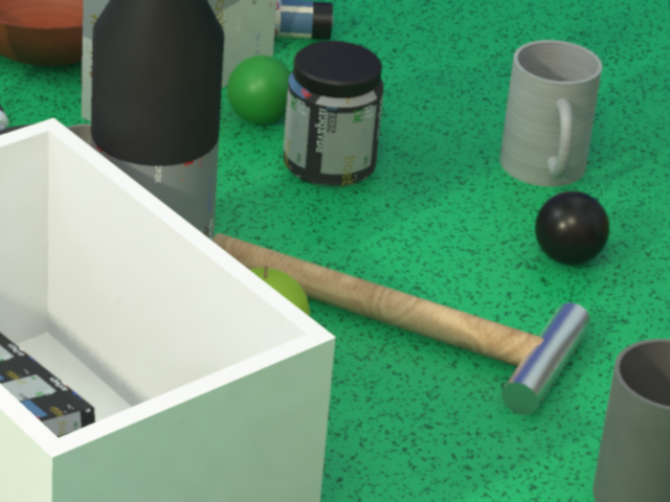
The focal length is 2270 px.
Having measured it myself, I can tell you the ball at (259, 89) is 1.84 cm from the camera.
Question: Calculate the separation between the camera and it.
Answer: It looks closer to 1.84 meters, so I'd double-check that 1.84 cm.

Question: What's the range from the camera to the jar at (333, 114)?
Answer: ~1.76 meters

